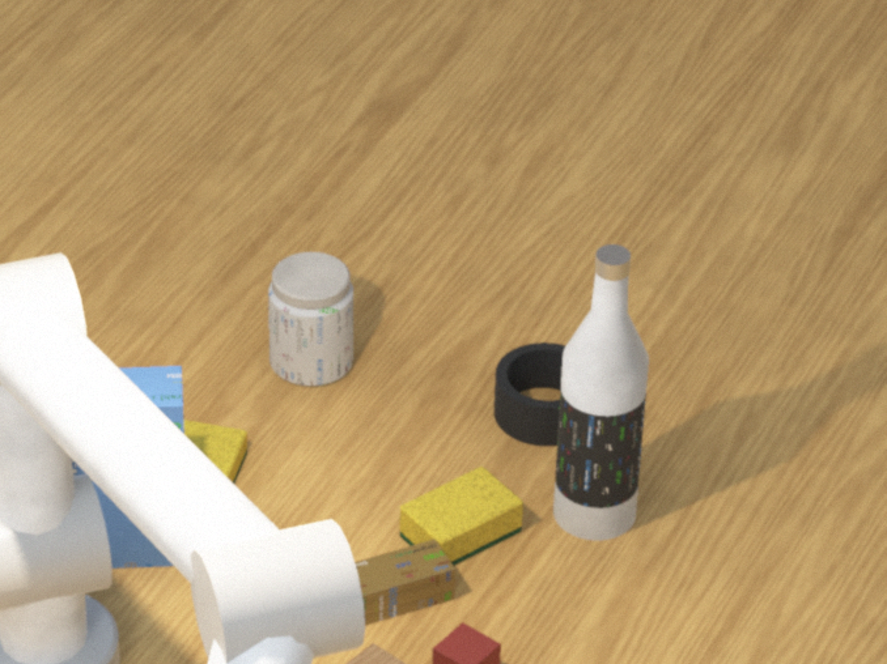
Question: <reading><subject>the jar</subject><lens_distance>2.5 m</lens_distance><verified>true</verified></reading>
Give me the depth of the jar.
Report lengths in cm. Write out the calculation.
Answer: Distance = 250.0 cm (your figure)
Answer: 250.0 cm
